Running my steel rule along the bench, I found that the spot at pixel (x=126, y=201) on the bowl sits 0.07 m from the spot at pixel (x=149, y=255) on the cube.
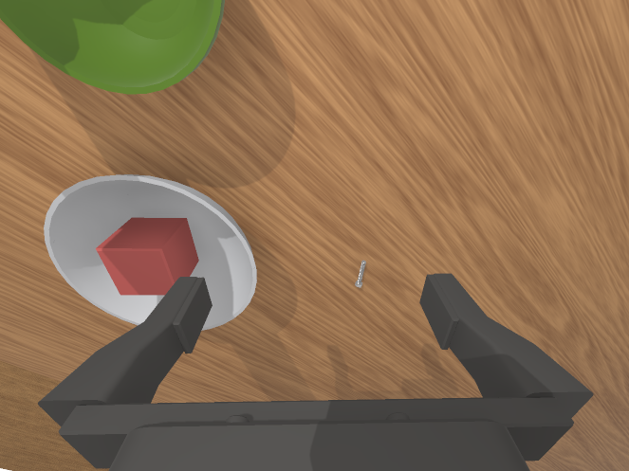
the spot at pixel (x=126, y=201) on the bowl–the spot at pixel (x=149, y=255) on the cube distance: 0.07 m
